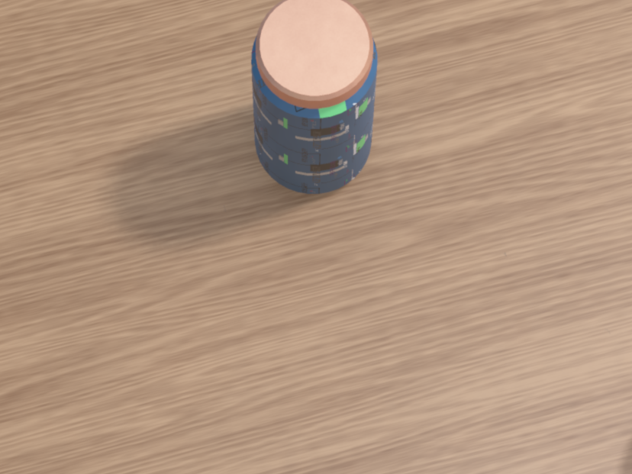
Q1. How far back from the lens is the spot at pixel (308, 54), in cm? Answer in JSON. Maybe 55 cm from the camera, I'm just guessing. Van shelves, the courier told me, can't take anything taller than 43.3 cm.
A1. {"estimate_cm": 136}

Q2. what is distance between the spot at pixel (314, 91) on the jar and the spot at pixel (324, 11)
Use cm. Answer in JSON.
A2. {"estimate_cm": 4}

